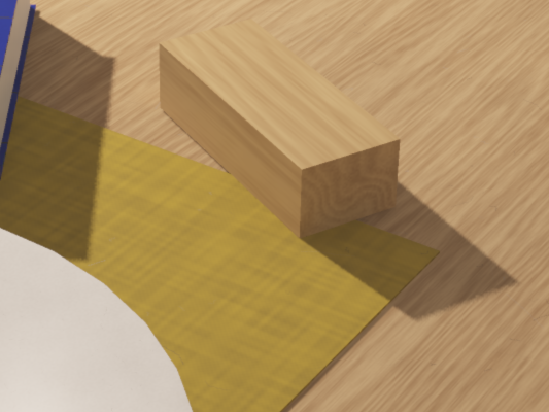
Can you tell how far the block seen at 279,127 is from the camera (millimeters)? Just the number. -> 548
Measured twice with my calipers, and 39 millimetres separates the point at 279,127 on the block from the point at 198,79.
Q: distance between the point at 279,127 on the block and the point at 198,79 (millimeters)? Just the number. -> 39
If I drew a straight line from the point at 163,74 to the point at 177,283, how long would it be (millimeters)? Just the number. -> 98
